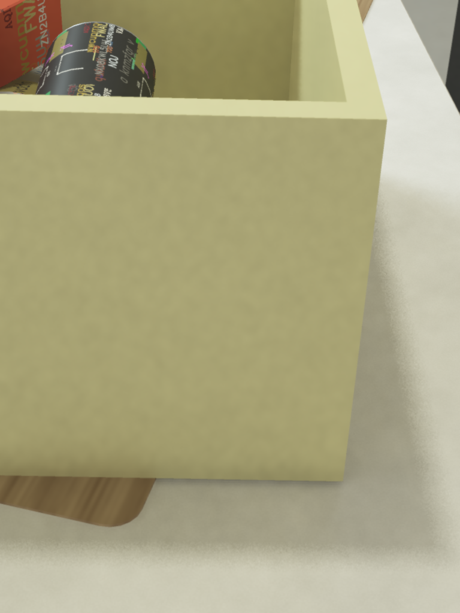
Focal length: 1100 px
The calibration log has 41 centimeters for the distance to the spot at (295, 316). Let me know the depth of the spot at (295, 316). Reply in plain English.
That's 41 centimeters.
